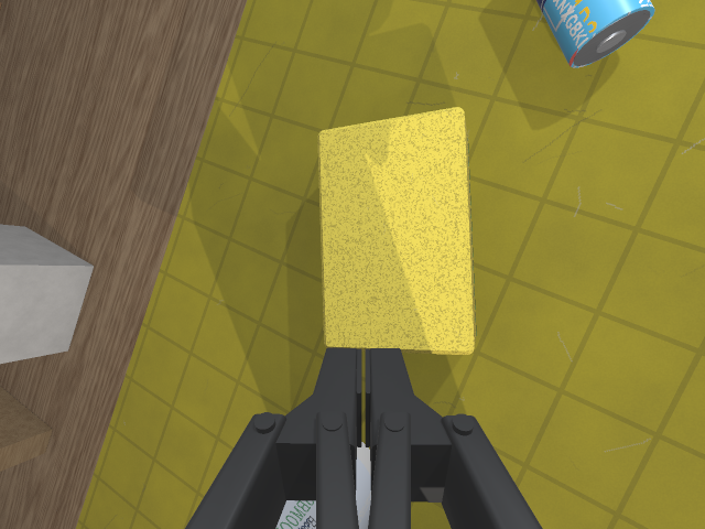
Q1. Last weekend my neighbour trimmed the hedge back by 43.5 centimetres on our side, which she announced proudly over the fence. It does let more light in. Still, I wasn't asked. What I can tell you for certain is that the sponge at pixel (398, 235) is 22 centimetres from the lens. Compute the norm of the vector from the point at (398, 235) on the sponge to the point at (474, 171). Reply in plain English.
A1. Straight line: 8.2 centimetres.

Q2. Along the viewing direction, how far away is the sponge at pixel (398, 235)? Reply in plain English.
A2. Depth: 22 centimetres.

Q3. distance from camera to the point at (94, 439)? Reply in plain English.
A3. That's 178.4 centimetres.

